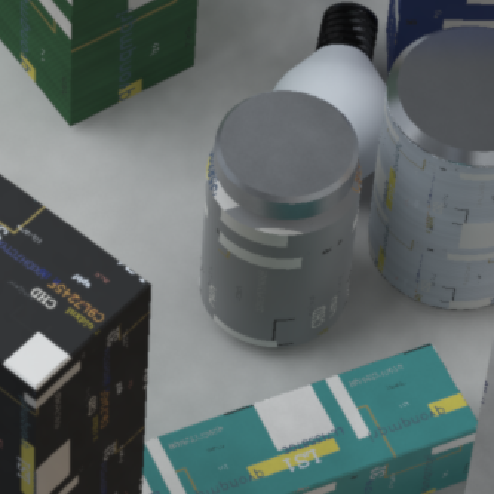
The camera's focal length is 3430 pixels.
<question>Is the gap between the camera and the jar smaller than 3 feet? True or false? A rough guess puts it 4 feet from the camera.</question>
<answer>False.</answer>
